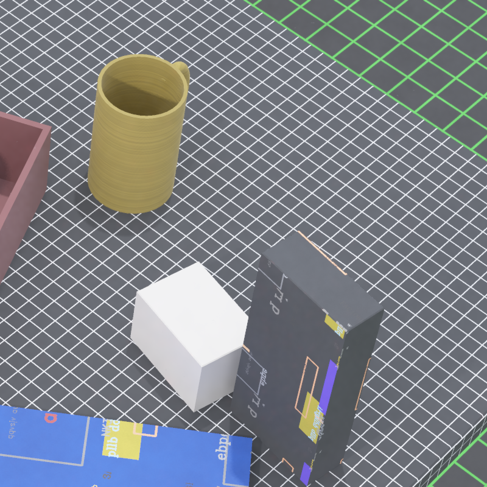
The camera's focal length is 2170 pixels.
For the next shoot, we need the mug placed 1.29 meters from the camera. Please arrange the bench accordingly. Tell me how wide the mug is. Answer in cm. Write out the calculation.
Depth ≈ 173.3 cm
Endpoints: (93, 127), (180, 140)
Size in the image = sqrt((180 - 93)^2 + (140 - 127)^2) = 88 px
Real size = depth * size in the image / focal length = 173.3 * 88 / 2170 = 7.0 cm
